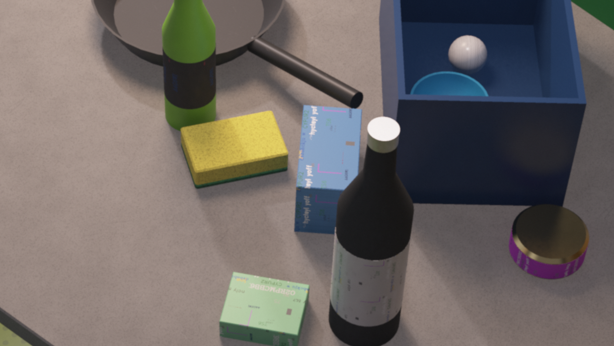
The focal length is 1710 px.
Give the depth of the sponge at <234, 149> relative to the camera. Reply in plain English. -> Estimated at 1.94 metres.
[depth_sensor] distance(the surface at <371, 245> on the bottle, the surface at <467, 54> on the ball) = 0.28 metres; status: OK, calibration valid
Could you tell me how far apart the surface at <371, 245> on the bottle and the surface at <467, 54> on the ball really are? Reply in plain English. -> Using the given value, 0.28 metres.
